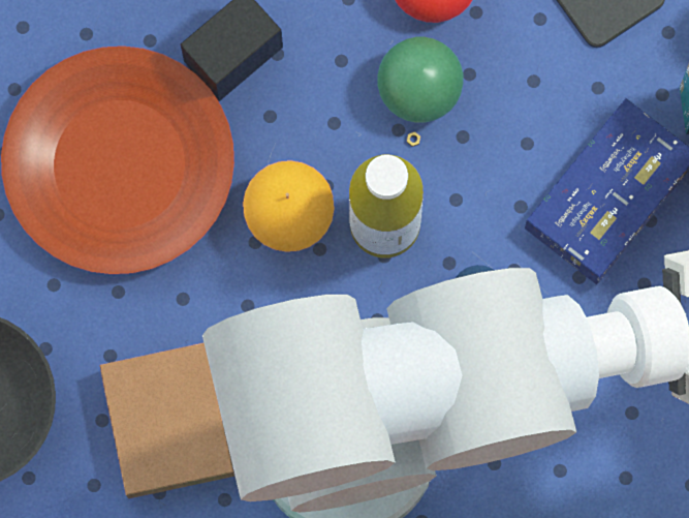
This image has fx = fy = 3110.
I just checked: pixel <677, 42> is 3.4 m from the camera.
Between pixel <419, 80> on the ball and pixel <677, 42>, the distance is 0.3 m.
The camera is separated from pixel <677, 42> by 3.4 m.
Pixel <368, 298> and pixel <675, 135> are 0.37 m apart.
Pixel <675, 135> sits 3.33 m from the camera.
